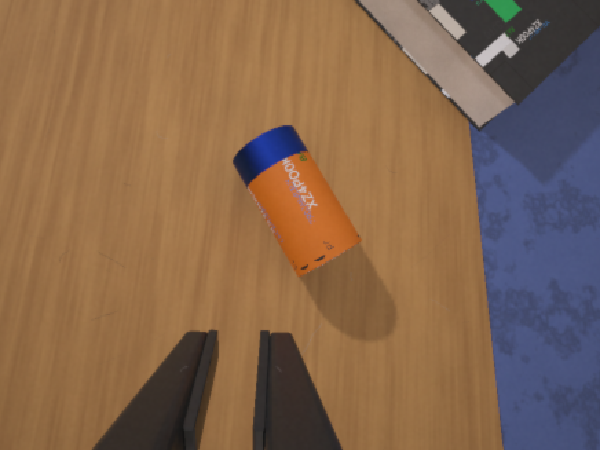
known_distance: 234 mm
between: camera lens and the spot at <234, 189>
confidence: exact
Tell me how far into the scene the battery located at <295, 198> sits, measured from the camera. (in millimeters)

201 mm

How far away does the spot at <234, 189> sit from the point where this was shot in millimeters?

234 mm

